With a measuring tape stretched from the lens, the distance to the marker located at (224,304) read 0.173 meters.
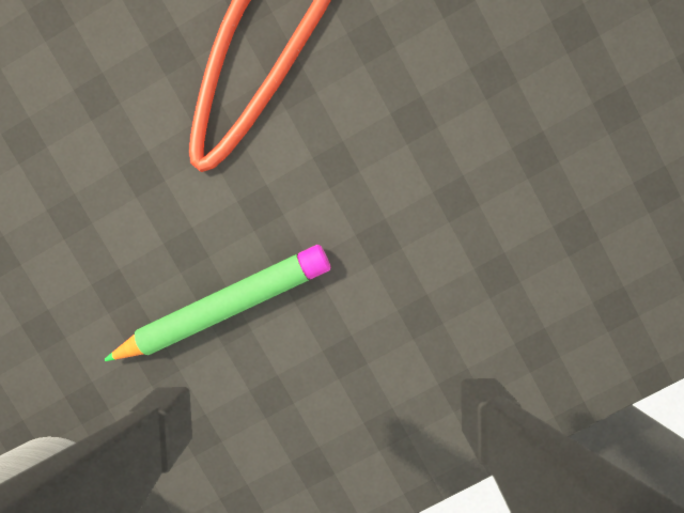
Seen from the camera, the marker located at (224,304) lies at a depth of 0.173 meters.
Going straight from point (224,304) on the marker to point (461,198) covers 0.105 meters.
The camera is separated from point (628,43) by 0.172 meters.
